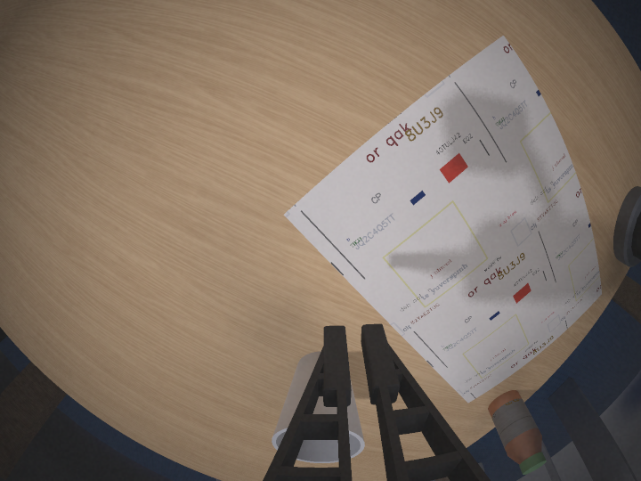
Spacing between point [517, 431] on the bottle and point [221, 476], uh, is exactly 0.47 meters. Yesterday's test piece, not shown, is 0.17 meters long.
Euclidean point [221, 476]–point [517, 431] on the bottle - 0.47 meters
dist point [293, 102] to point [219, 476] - 0.57 meters
